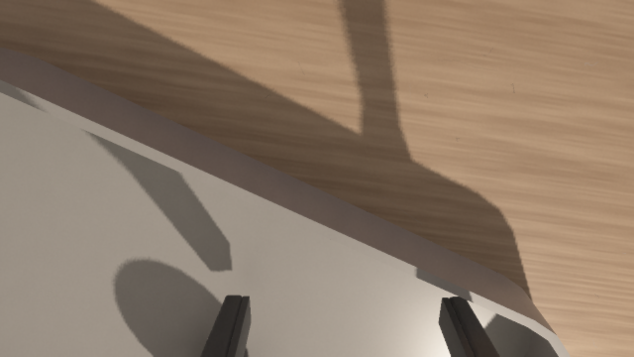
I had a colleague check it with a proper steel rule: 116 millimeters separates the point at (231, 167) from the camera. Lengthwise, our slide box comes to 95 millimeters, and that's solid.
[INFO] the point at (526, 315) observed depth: 124 millimeters
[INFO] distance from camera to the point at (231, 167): 116 millimeters
